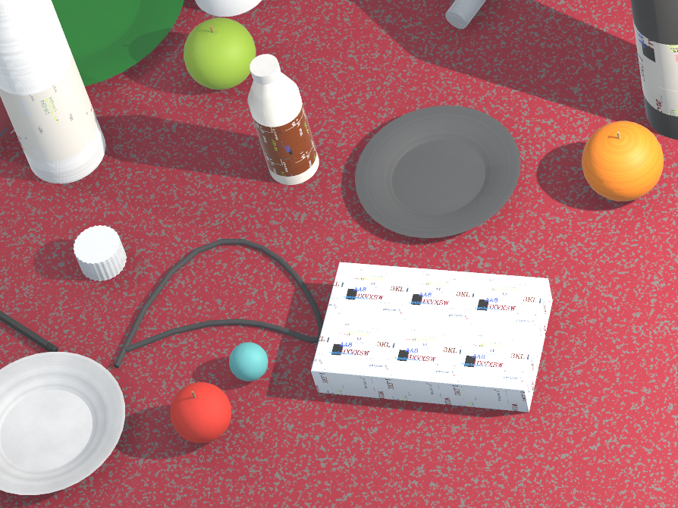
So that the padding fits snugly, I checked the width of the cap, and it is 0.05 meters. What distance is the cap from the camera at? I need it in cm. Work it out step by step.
Actual size ≈ 5.0 cm (as stated)
Opposite edges: (78, 262), (121, 244)
Apparent size = √((121 - 78)² + (262 - 244)²) = 47 px
Focal length ≈ 2830 px
Distance from the camera = focal length · actual size / apparent size = 2830 · 5.0 / 47 = 301.1 cm
